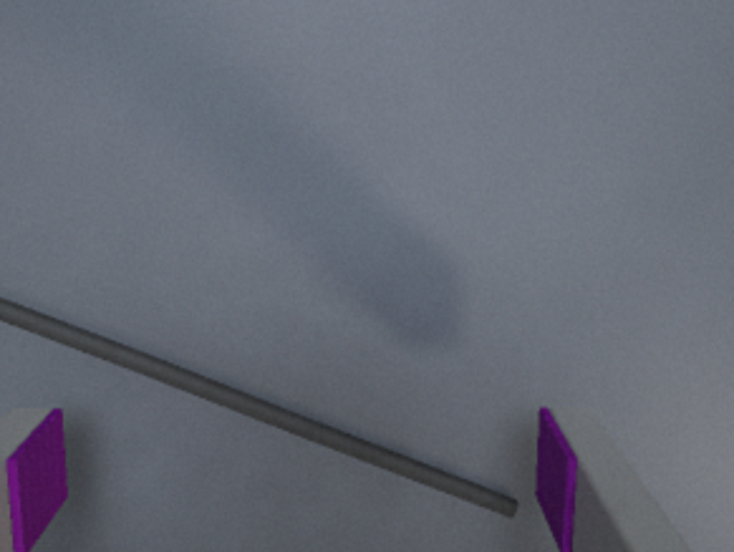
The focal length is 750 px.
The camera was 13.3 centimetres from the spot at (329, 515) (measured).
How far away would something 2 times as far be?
26.6 centimetres
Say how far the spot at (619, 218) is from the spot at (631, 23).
3 centimetres
